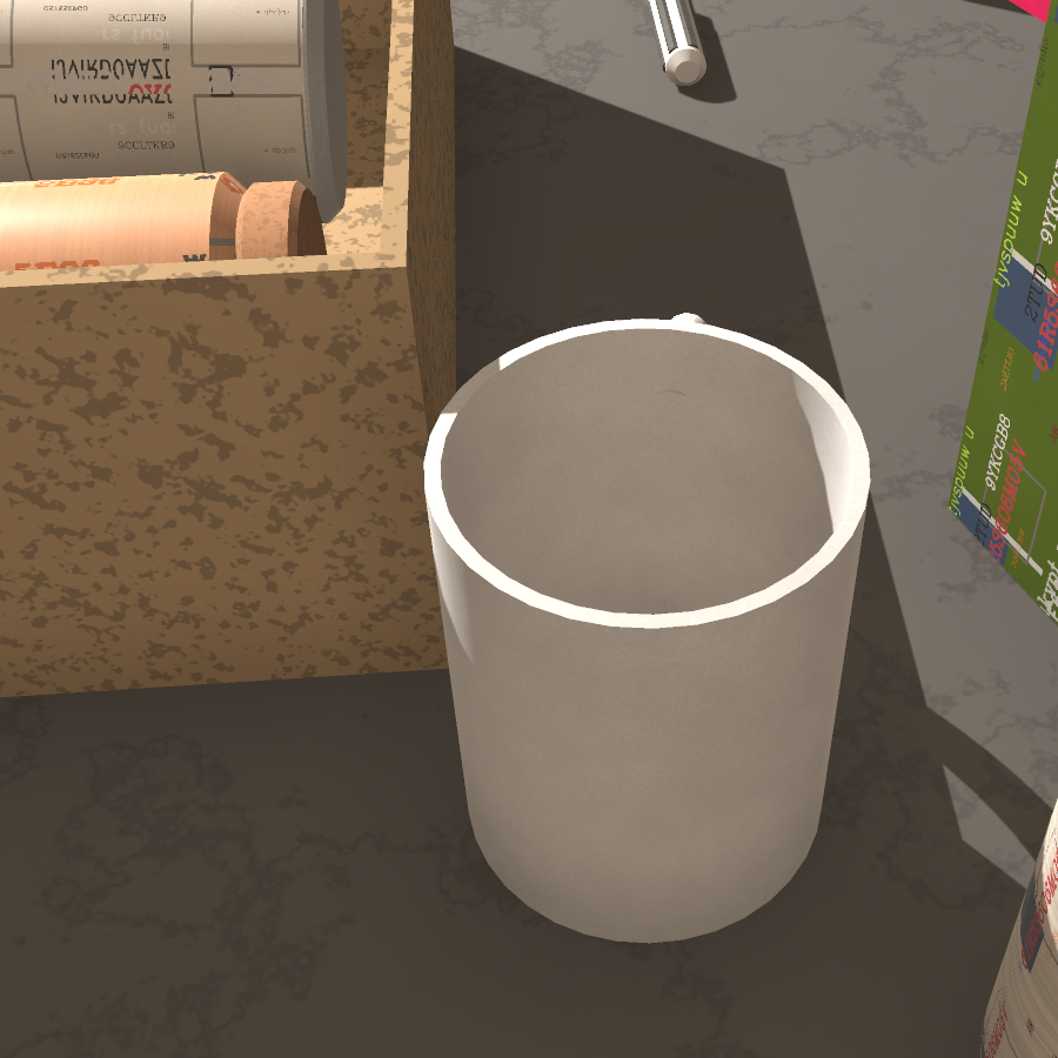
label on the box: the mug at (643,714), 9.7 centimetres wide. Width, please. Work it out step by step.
Real span = 9.7 cm, as given
Answer: 9.7 cm
